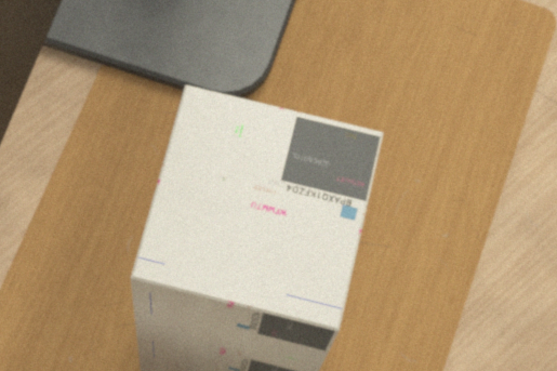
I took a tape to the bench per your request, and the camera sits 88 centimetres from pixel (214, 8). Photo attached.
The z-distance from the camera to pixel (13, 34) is 62 centimetres.
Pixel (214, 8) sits 88 centimetres from the camera.
